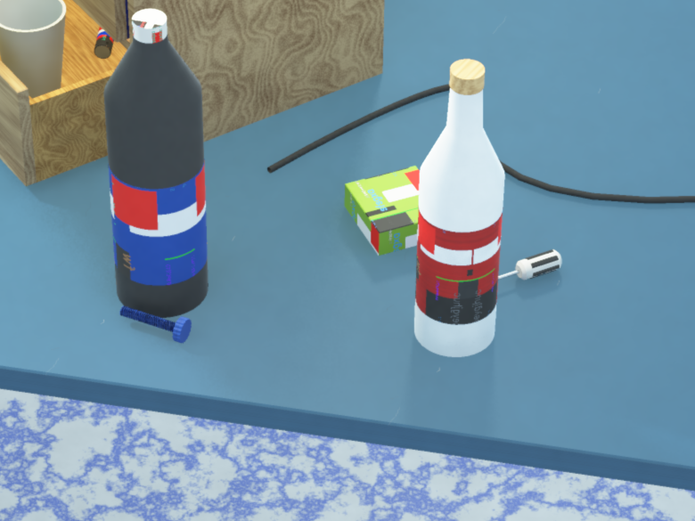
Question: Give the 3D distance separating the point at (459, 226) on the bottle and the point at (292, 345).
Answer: 0.22 m

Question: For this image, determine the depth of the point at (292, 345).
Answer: 2.36 m

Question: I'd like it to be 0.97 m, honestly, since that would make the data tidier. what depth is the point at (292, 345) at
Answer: 2.36 m

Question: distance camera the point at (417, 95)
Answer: 2.66 m

